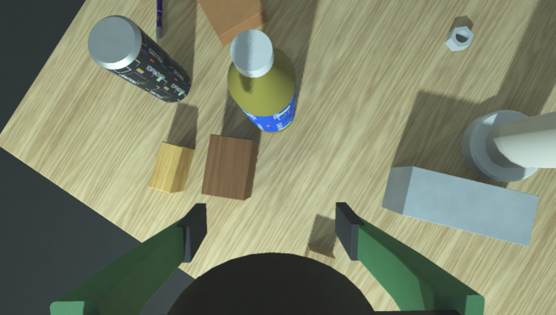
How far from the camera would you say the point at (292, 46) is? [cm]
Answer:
38.6cm
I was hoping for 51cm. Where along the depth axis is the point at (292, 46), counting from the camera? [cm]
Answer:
38.6cm
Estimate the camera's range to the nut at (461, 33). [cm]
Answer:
36.7cm
